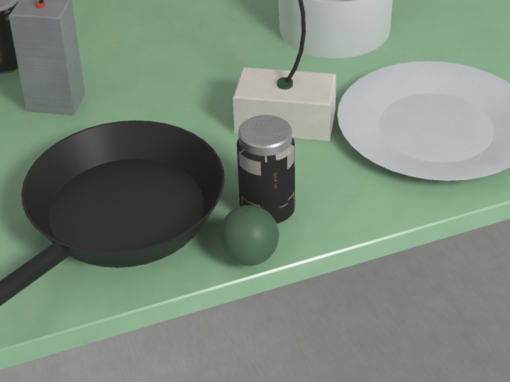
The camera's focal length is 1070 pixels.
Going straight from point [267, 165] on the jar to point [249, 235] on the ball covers 3.3 in.
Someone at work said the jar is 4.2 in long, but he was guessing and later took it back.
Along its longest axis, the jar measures 4.3 in.
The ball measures 2.5 in across.
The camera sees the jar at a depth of 47 in.
